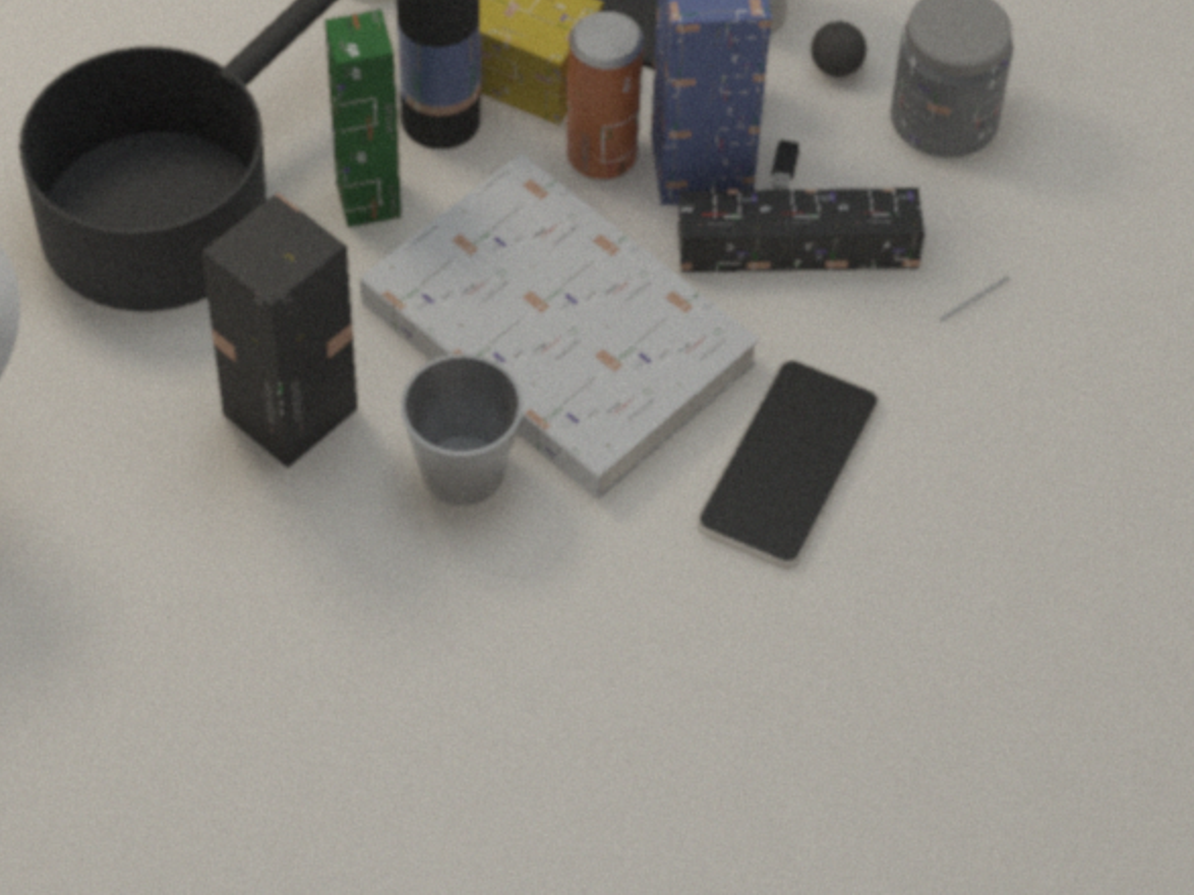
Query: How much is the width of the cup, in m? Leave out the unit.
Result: 0.07
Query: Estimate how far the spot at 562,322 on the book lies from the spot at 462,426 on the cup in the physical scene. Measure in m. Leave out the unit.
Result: 0.1
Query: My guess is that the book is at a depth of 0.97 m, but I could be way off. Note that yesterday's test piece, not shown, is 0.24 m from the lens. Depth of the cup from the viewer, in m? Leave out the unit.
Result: 2.06
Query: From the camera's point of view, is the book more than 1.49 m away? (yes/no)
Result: Yes.
